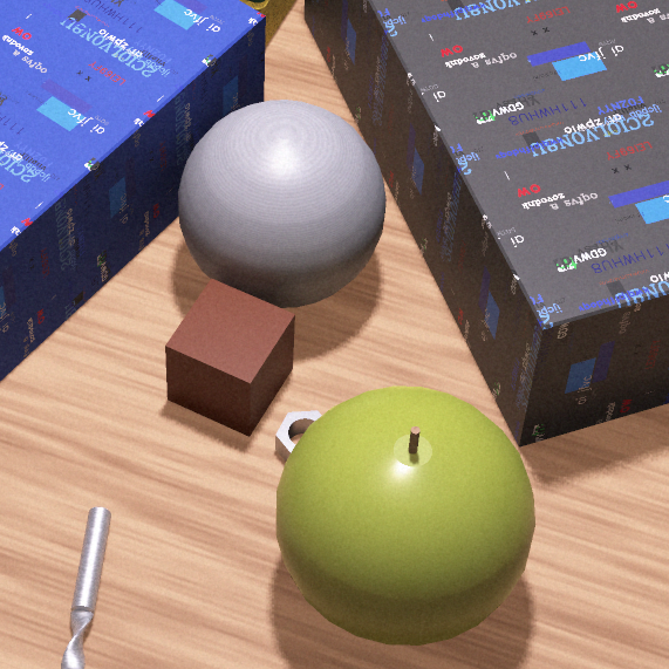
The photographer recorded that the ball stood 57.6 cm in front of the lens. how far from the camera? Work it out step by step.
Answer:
Distance ≈ 57.6 cm (your figure)
Answer: 57.6 cm
